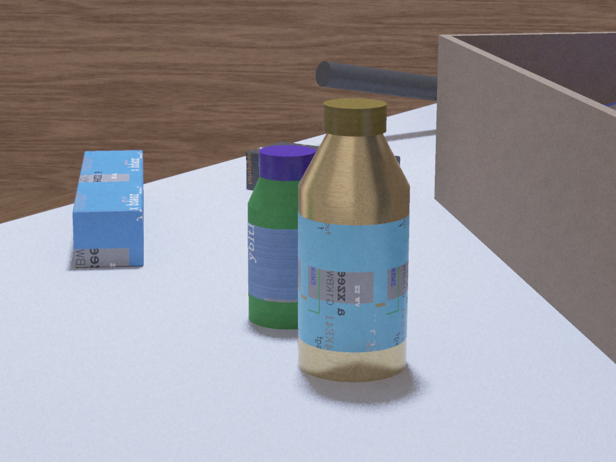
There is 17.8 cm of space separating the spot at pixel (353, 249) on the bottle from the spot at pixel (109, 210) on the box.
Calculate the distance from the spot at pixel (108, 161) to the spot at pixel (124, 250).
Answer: Straight line: 10.6 cm.
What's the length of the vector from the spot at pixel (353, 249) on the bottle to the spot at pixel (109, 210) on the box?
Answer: Based on your figure, 17.8 cm.
